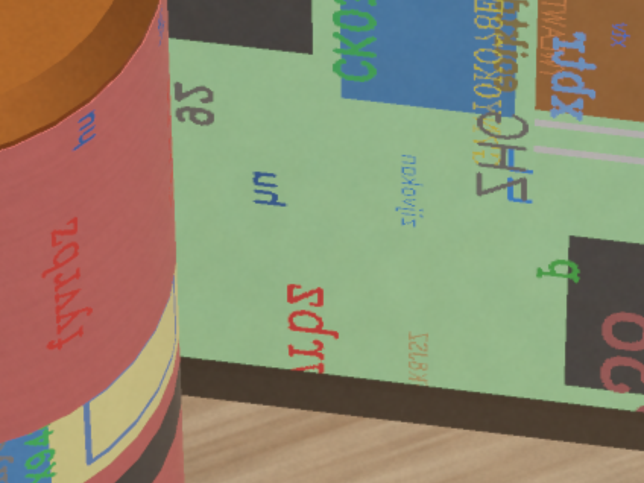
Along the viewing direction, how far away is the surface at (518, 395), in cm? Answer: 110.8 cm
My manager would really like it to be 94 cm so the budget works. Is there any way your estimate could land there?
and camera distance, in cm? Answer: 110.8 cm
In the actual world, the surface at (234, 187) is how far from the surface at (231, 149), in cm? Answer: 0.9 cm
